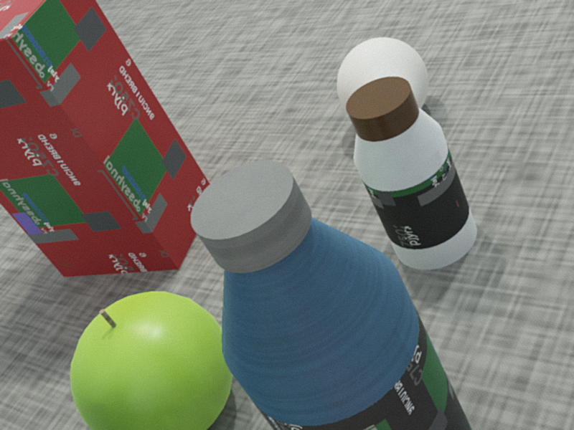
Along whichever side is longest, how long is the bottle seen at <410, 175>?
About 98 mm.
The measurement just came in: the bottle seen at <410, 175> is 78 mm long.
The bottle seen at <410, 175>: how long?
78 mm.
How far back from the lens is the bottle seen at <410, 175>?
271 mm from the camera.
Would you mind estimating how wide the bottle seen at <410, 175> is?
33 mm wide.
